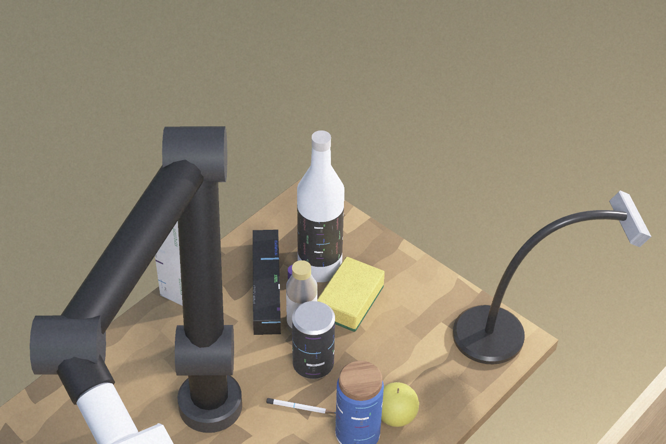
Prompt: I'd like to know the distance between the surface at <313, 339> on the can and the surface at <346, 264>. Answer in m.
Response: It's about 0.22 m.

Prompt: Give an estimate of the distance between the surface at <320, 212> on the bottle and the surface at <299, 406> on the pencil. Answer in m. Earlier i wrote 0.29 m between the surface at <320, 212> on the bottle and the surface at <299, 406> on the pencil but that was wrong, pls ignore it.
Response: My estimate is 0.31 m.

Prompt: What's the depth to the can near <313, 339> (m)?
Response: Around 1.88 m.

